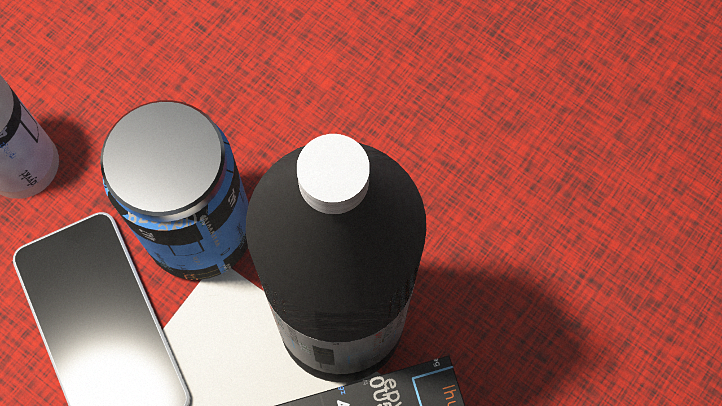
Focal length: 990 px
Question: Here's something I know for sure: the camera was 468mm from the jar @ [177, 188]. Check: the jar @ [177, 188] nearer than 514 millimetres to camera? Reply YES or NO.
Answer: YES

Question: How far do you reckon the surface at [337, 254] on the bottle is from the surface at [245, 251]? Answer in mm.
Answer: 229

